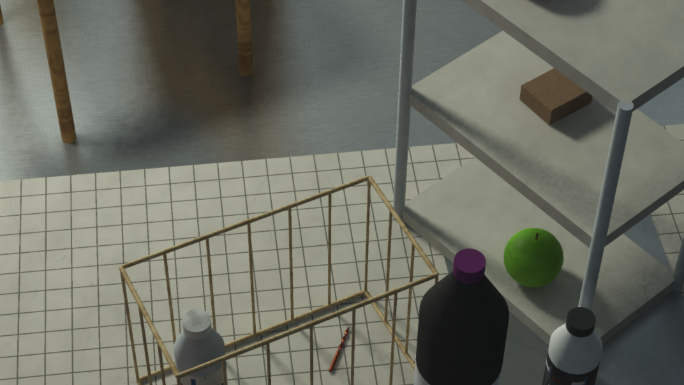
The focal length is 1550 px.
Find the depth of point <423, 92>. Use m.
1.74 metres
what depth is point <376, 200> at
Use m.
1.92 metres
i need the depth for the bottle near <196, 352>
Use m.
1.61 metres
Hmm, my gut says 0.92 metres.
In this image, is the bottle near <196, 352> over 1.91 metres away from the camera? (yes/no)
no
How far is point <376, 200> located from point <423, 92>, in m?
0.22 metres
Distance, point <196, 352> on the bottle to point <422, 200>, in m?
0.41 metres
